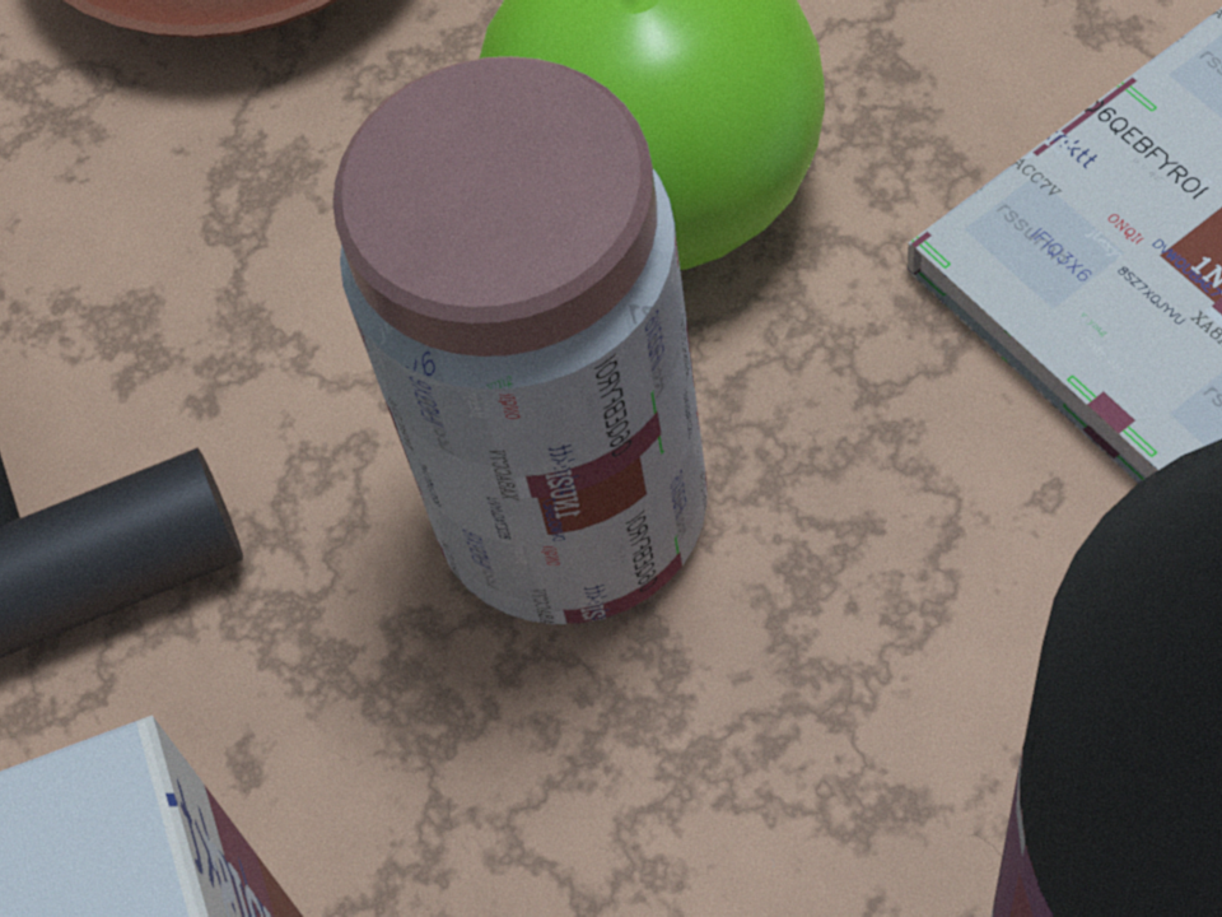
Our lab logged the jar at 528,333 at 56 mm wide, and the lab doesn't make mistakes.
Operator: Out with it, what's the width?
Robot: In reality, the jar at 528,333 is 56 mm wide.
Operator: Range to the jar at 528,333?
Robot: The jar at 528,333 sits 362 mm from the camera.
